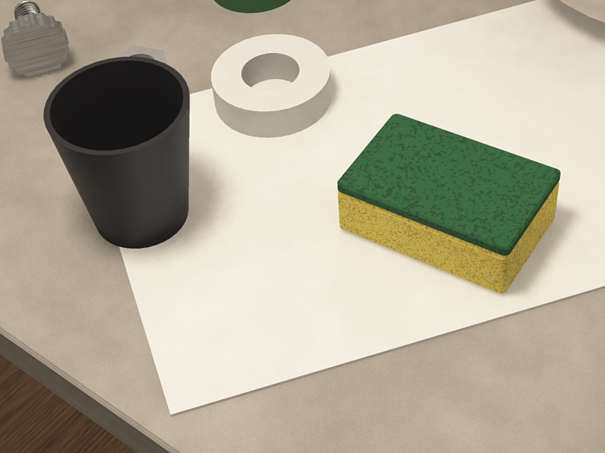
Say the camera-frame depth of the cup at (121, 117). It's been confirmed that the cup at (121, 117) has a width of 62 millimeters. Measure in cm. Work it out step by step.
Actual span = 6.2 cm (from the question)
Edges: (58, 151), (188, 153)
Span in pixels = √((188 − 58)² + (153 − 151)²) = 130 px
Focal length ≈ 1200 px
Distance = focal length × actual span / span in pixels = 1200 × 6.2 / 130 = 57.2 cm
